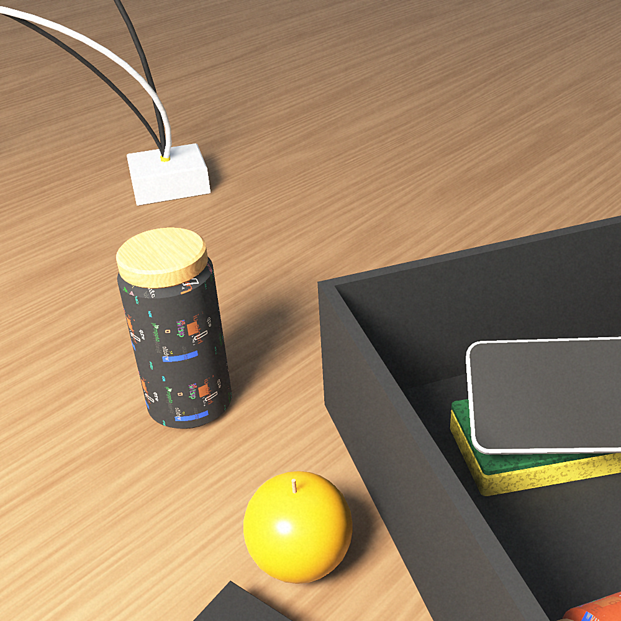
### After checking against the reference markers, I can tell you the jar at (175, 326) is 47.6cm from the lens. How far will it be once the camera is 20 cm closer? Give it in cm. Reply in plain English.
That comes to 27.6 cm.

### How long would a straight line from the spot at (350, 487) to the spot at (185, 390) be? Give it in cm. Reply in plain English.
In the real scene, the spot at (350, 487) and the spot at (185, 390) are separated by 12.5 cm, point to point.

